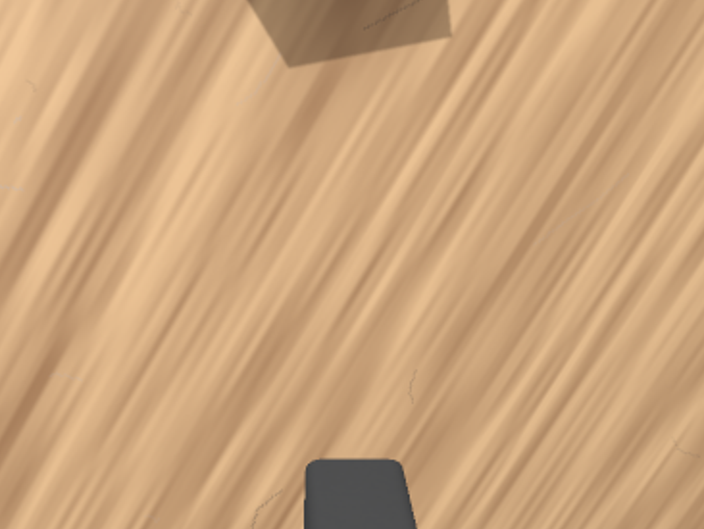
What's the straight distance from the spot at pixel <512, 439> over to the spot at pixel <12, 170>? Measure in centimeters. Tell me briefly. 11.3 cm
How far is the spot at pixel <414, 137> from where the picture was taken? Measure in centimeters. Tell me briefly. It's about 16 cm away.
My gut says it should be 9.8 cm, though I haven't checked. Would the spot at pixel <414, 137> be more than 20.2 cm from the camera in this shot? nope
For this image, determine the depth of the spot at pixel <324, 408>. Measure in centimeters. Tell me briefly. Approximately 16.5 cm.
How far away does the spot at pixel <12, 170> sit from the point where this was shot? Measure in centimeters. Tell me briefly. About 14 cm from the camera.
